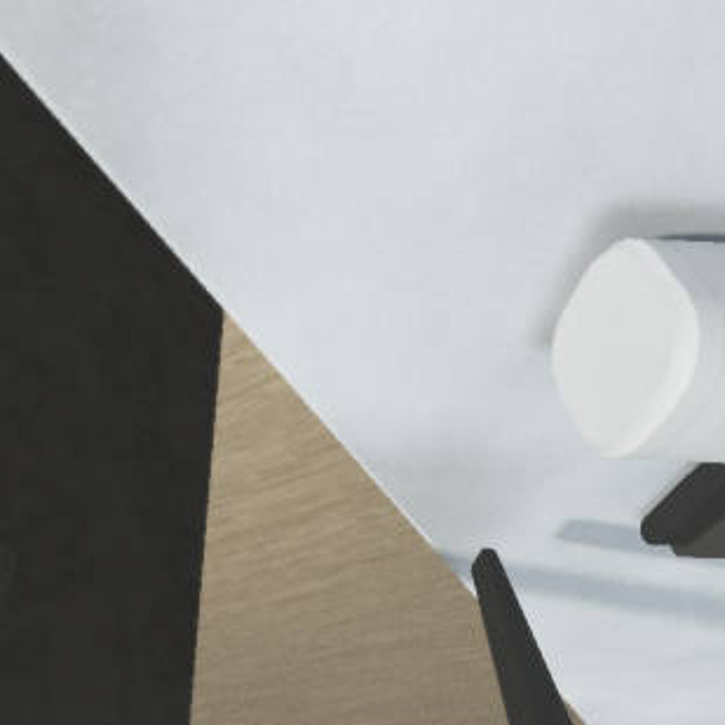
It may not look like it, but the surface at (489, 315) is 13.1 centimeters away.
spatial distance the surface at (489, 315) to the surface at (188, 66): 7.5 centimeters
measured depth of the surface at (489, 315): 13.1 centimeters
